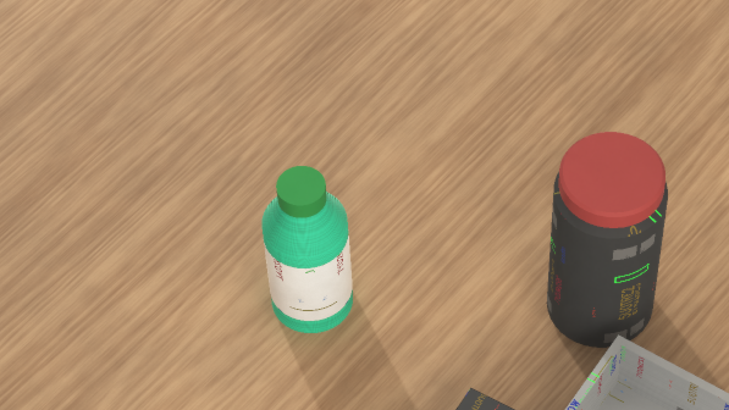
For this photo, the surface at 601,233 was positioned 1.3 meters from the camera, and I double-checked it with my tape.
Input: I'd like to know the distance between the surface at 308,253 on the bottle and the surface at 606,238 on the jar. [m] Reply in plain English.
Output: Between the surface at 308,253 on the bottle and the surface at 606,238 on the jar, the distance is 0.19 meters.
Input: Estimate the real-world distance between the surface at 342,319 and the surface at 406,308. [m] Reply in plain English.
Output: Between the surface at 342,319 and the surface at 406,308, the distance is 0.04 meters.
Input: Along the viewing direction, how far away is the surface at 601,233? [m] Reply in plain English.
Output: The z-distance from the camera to the surface at 601,233 is 1.3 meters.
